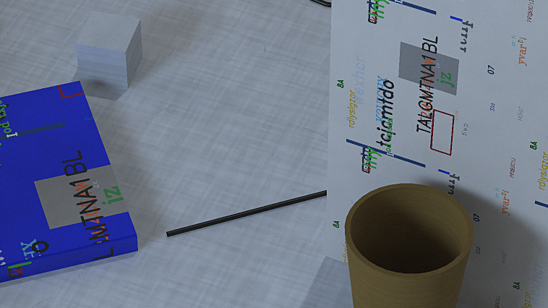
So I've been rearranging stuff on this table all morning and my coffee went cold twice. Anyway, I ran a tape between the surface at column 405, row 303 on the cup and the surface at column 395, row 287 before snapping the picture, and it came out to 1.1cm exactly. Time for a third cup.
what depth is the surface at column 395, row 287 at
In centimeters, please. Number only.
86
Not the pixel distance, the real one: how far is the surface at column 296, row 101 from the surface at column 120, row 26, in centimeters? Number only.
9.2
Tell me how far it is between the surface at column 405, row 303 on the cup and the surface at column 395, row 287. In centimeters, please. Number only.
1.1
